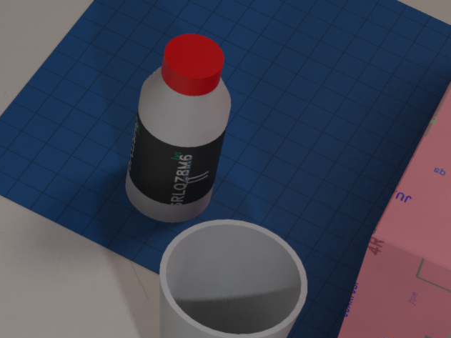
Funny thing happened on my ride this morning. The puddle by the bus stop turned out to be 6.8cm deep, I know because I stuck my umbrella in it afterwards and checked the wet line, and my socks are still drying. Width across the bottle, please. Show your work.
Depth: about 105.9 cm
Opposite edges: (135, 118), (224, 137)
Size in pixels = sqrt((224 - 135)^2 + (137 - 118)^2) = 91 px
Focal length: about 2070 px
Actual size = depth * size in pixels / focal length = 105.9 * 91 / 2070 = 4.7 cm
